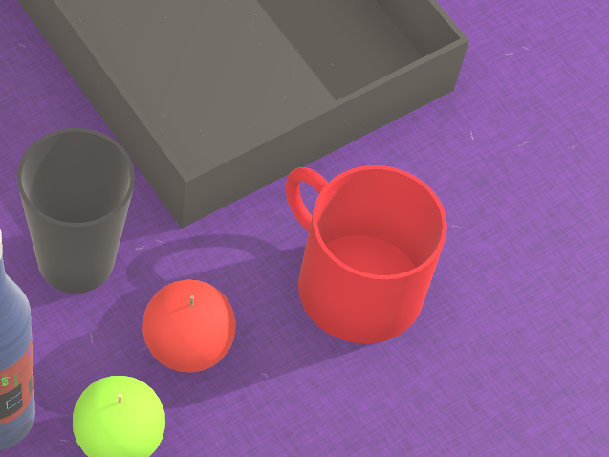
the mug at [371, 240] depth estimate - 133 centimetres
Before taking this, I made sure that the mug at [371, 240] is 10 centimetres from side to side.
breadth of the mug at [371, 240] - 10 centimetres
